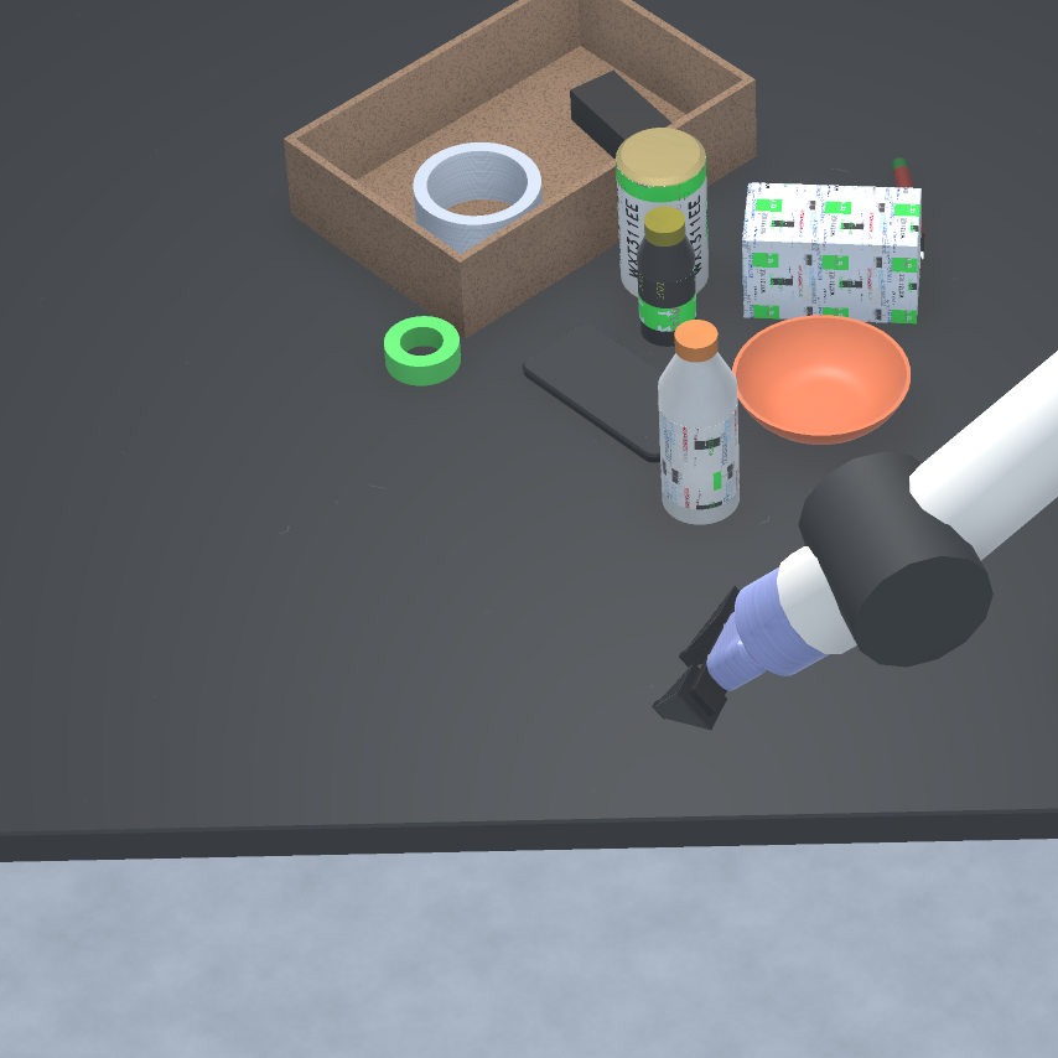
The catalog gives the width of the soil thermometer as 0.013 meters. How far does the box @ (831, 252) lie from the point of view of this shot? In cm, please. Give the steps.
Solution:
True size ≈ 13.0 cm
Opposite edges: (742, 250), (919, 256)
Size in pixels = √((919 − 742)² + (256 − 250)²) = 177 px
Focal length ≈ 4880 px
Distance from the camera = focal length × true size / size in pixels = 4880 × 13.0 / 177 = 358.4 cm
